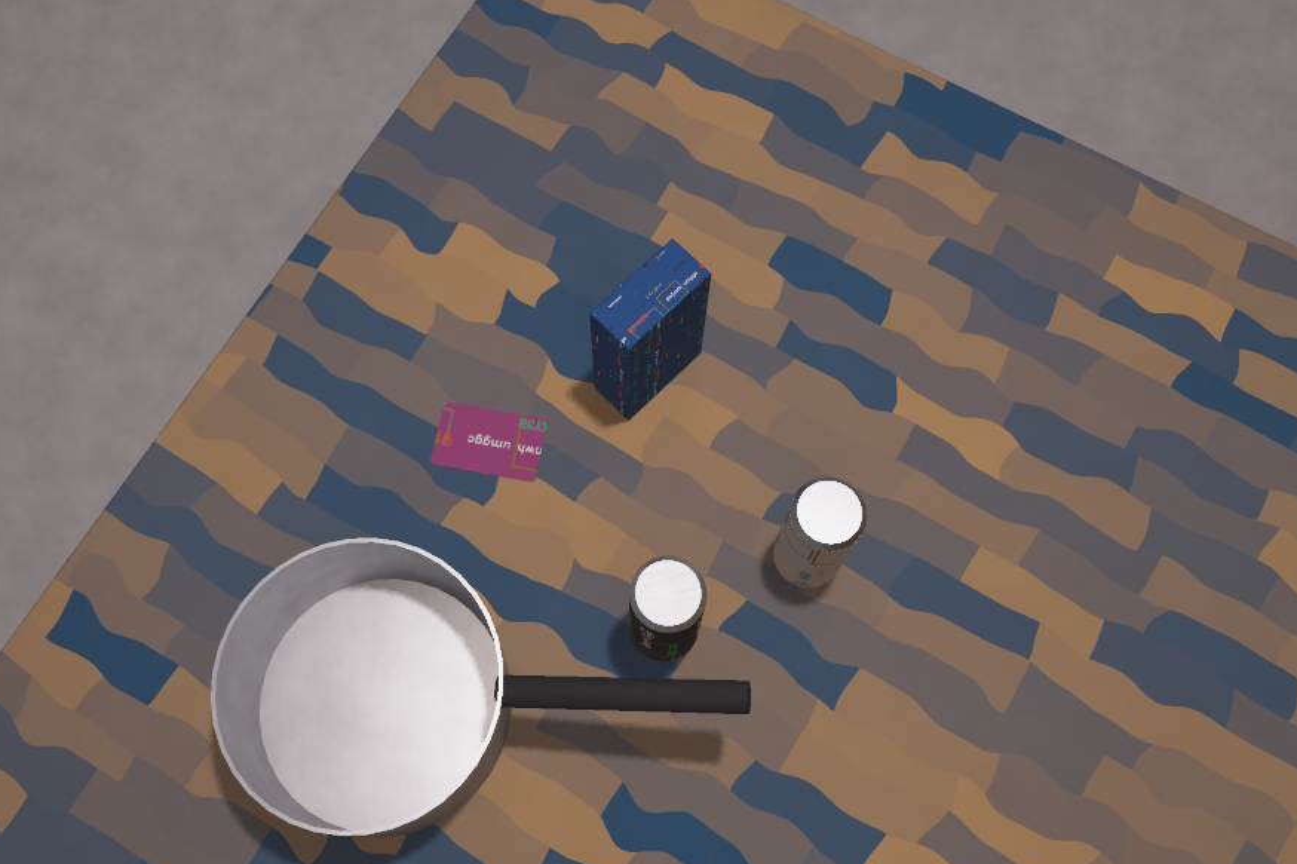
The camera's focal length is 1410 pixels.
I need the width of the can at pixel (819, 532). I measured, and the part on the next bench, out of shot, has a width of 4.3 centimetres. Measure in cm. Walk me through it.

Depth ≈ 97.2 cm
Edges: (787, 517), (851, 549)
Size in the image = √((851 - 787)² + (549 - 517)²) = 72 px
Physical size = depth · size in the image / focal length = 97.2 · 72 / 1410 = 5.0 cm
